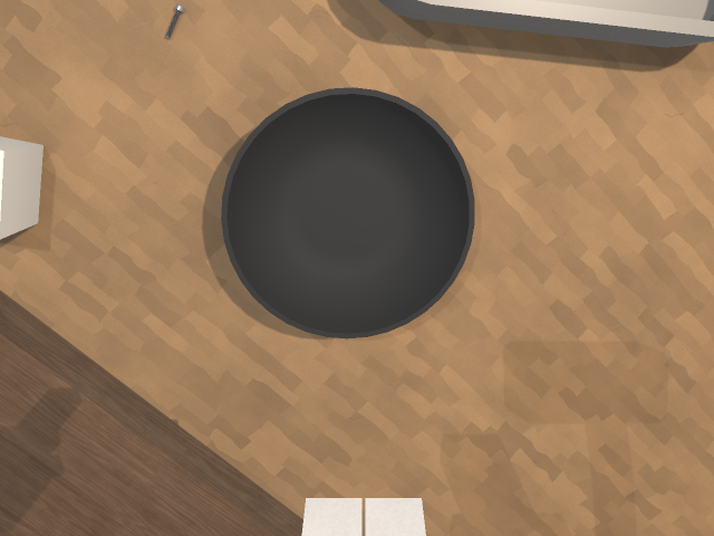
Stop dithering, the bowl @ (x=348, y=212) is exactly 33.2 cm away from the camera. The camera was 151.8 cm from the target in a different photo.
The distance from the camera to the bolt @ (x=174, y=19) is 29.9 cm.
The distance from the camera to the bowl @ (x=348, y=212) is 33.2 cm.
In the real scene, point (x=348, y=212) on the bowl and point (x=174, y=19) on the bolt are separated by 13.6 cm, point to point.
